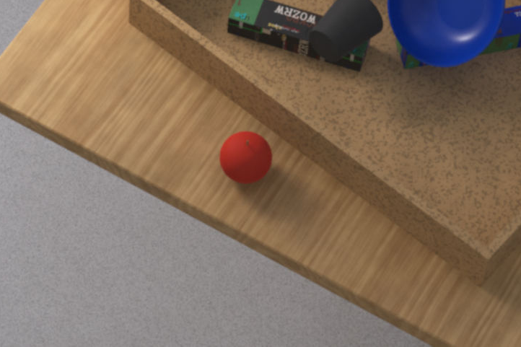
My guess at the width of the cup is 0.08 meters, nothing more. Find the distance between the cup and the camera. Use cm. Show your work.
True span: about 6.2 cm
Edges: (328, 10), (361, 44)
Span in pixels = sqrt((361 - 328)^2 + (44 - 10)^2) = 47 px
Focal length: about 2510 px
Distance = focal length * true span / span in pixels = 2510 * 6.2 / 47 = 331.1 cm
